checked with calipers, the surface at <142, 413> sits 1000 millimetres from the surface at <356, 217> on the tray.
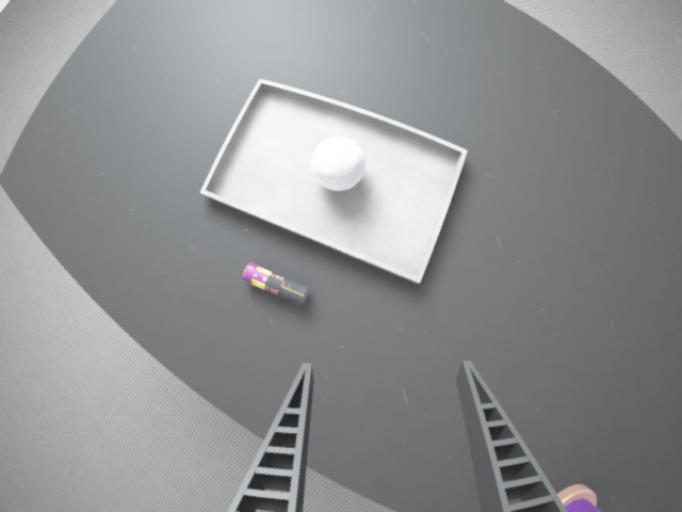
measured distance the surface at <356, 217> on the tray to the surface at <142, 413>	1000 millimetres.
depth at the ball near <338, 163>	232 millimetres.
